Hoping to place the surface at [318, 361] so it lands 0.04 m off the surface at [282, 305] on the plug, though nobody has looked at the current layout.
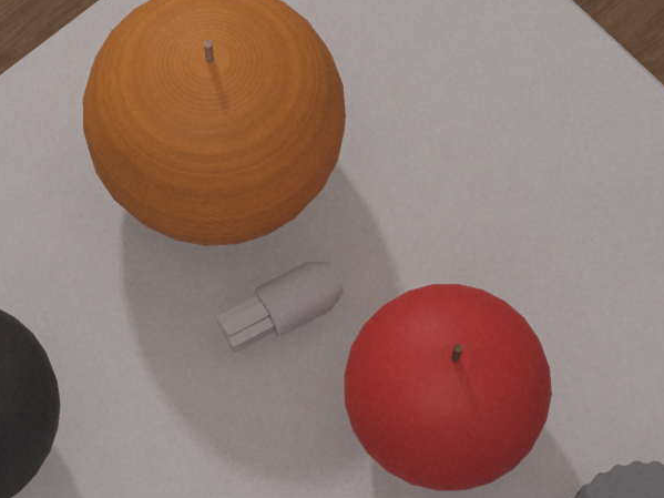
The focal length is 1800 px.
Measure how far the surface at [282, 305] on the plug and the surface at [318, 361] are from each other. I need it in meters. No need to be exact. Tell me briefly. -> Close to 0.02 m.
